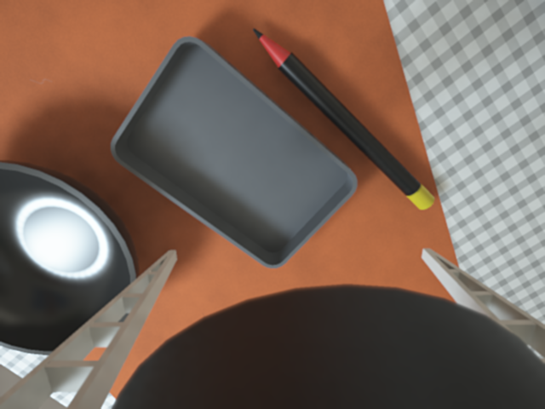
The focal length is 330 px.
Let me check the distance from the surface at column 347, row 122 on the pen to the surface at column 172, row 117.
The distance is about 9 cm.
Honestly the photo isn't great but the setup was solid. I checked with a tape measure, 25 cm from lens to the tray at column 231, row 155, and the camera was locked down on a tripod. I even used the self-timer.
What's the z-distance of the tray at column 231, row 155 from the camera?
It's 25 cm away.
